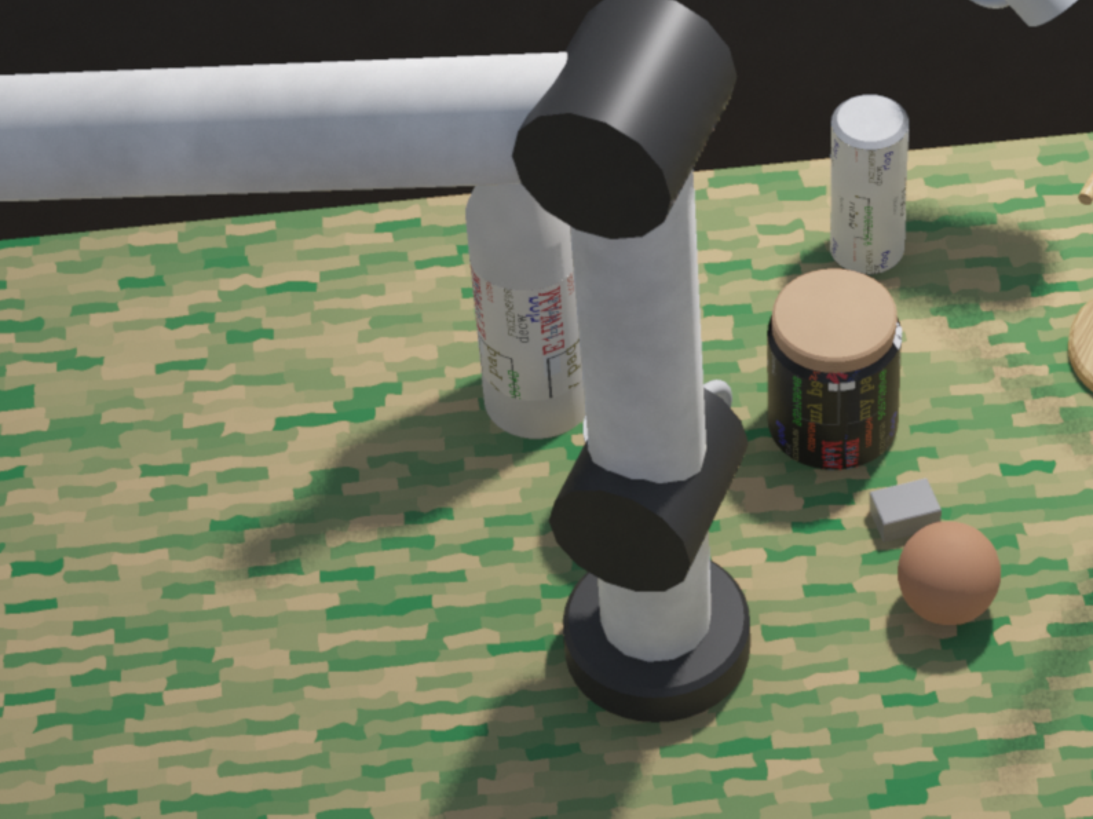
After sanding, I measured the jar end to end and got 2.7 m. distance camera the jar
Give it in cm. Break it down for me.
2.7 m can't be right, so I'll go by the picture.
True size ~ 13.6 cm
Opposite edges: (834, 270), (834, 470)
Apparent size = 470 - 270 = 200 px
Focal length ~ 3360 px
Depth = focal length * true size / apparent size = 3360 * 13.6 / 200 = 228.5 cm
